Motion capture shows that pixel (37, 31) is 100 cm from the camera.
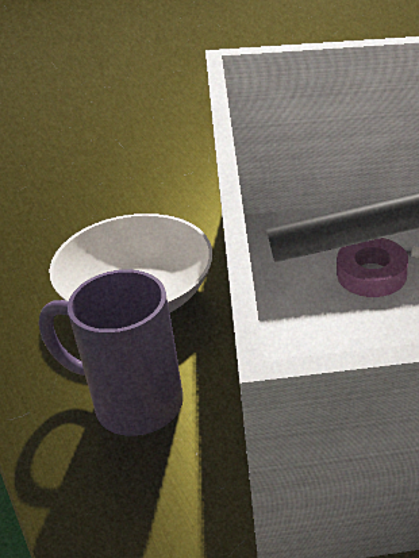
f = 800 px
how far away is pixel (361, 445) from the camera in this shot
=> 35.2 cm
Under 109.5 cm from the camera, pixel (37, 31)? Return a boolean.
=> true
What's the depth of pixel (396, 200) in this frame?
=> 38.6 cm
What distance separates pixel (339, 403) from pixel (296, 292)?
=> 24.5 cm
